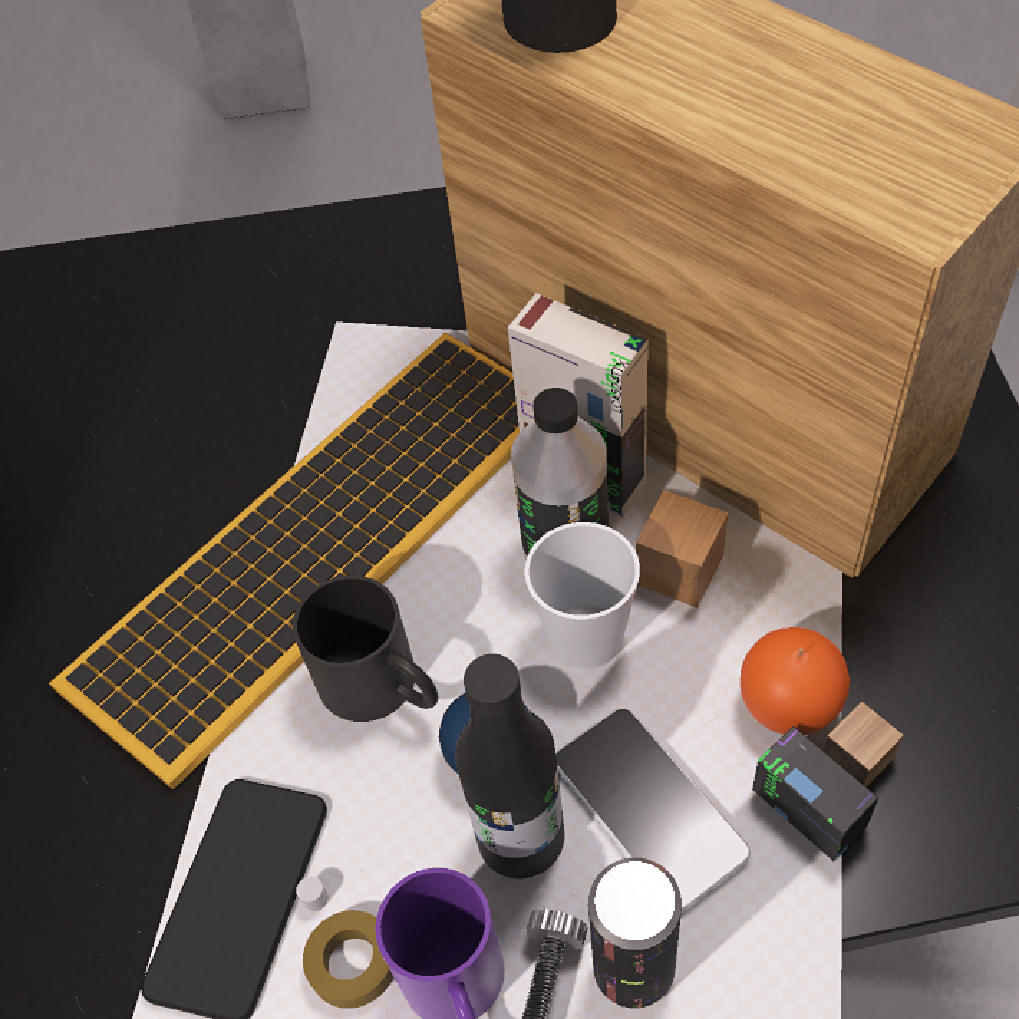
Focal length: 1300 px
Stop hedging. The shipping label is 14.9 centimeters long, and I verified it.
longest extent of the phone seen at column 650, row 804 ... 14.3 centimeters.
